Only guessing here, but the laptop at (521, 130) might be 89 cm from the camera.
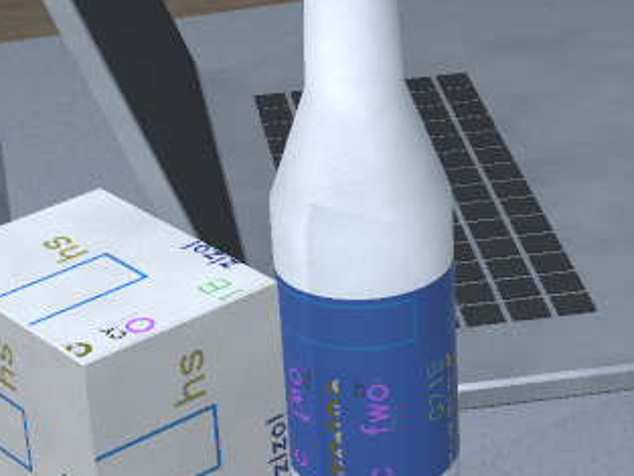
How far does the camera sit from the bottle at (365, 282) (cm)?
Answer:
69.2 cm.
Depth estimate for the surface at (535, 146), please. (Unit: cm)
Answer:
103.9 cm.
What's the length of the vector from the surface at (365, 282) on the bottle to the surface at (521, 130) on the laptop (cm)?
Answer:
38 cm.
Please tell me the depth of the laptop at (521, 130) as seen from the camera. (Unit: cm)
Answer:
105.7 cm.
